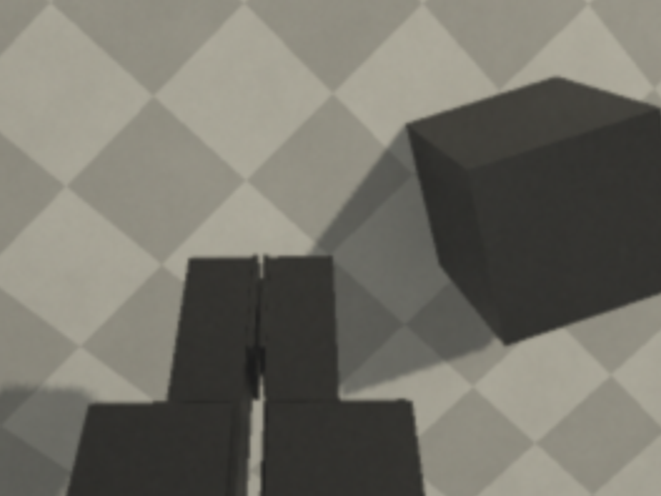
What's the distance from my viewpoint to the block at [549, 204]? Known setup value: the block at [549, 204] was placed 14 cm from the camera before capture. 14 cm
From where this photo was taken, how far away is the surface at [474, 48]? 16.7 cm
